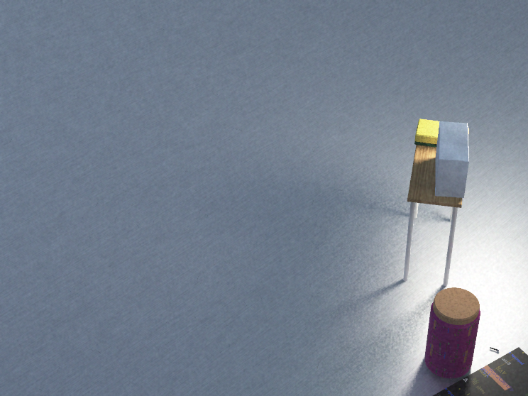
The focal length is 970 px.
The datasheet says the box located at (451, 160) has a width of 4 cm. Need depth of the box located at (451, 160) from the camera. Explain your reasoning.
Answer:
True span ≈ 4.0 cm (from the question)
Opposite edges: (435, 158), (469, 160)
Span in pixels = √((469 − 435)² + (160 − 158)²) = 34 px
Depth = focal length × true span ÷ span in pixels = 970 × 4.0 ÷ 34 = 114.1 cm
